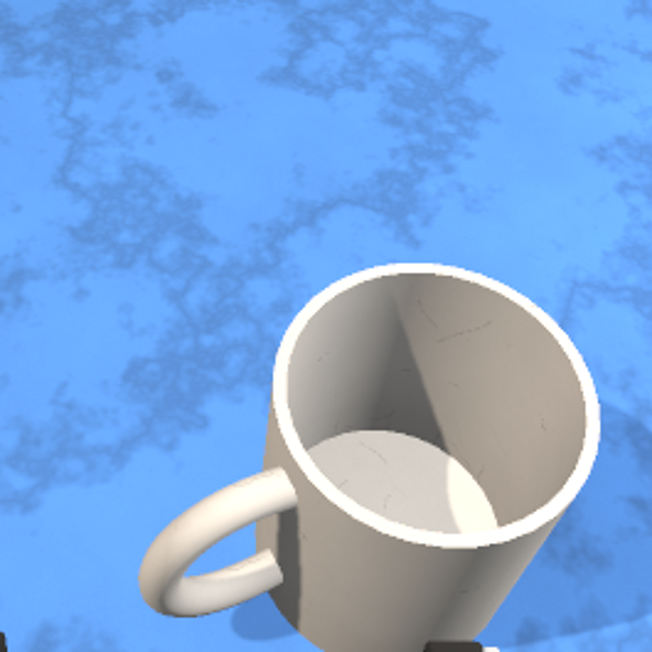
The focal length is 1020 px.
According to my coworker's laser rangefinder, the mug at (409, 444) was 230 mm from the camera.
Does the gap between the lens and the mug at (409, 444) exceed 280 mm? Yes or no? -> No
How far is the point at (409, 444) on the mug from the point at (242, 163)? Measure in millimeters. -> About 95 mm
